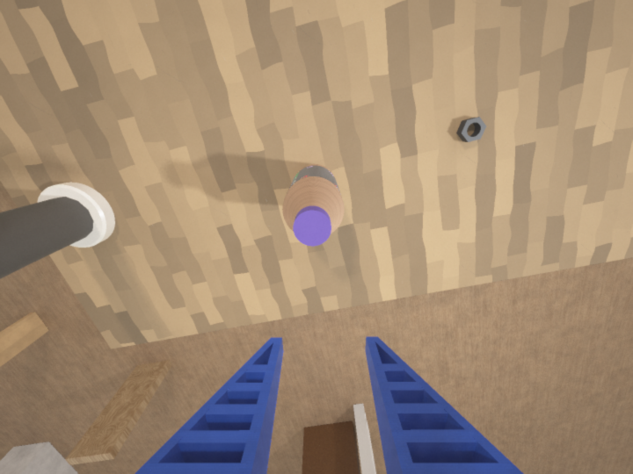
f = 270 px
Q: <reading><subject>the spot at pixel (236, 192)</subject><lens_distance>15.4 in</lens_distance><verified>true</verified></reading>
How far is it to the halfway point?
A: 7.7 in
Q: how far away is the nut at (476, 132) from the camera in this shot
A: 13.8 in
